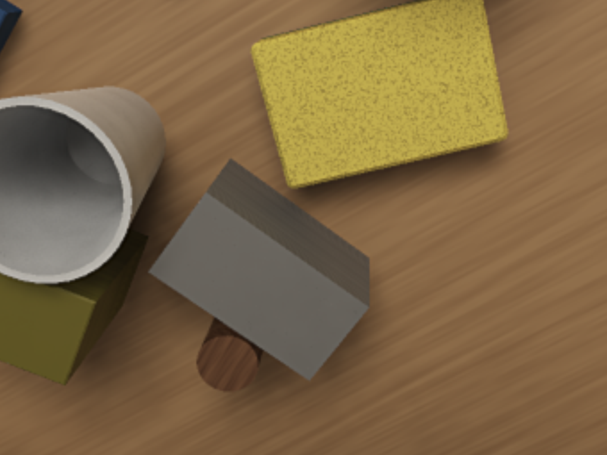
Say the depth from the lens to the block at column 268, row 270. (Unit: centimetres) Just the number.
37.8
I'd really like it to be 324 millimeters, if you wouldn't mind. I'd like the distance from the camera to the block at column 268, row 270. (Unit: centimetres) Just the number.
37.8
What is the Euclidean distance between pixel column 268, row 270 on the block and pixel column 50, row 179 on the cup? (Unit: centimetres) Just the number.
11.1
